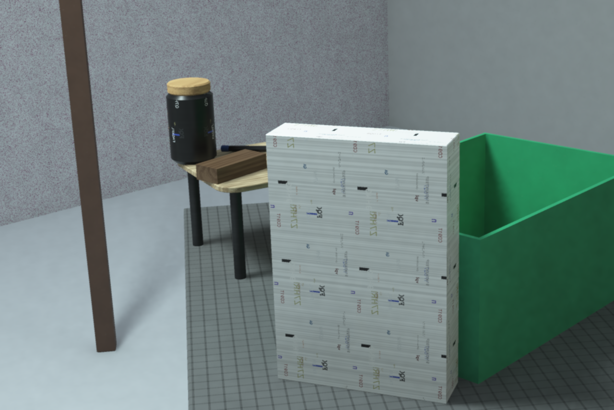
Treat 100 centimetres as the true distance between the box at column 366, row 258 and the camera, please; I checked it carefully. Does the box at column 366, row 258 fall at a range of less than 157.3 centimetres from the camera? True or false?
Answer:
True.
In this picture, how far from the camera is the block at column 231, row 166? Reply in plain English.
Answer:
That's 131.7 centimetres.
